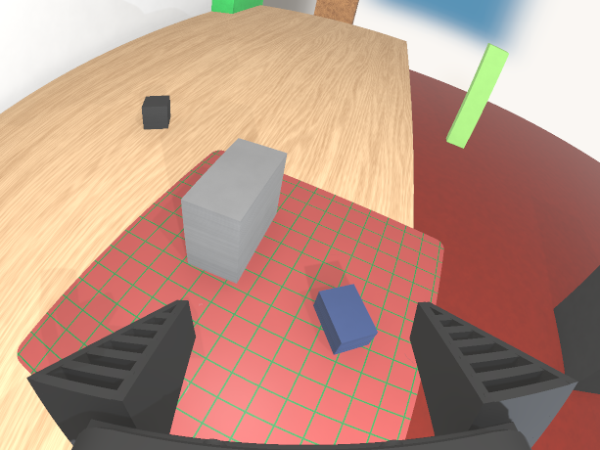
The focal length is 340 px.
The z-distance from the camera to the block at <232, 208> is 0.275 meters.
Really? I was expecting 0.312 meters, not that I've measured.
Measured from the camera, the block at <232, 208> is 0.275 meters away.
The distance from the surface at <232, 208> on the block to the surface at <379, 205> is 0.242 meters.
